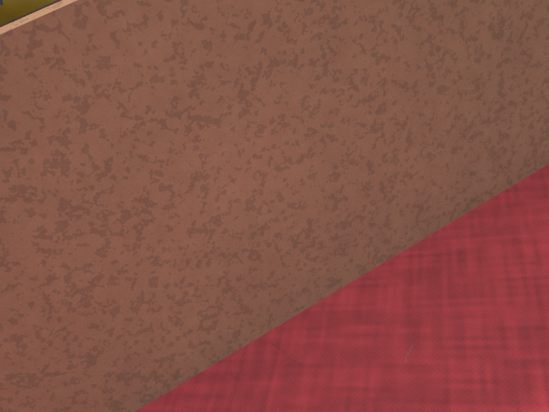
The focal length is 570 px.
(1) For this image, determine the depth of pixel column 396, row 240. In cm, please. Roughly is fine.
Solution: around 20 cm
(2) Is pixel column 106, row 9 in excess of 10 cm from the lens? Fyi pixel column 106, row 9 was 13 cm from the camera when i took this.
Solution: yes
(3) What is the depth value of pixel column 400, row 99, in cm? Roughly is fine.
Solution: around 18 cm
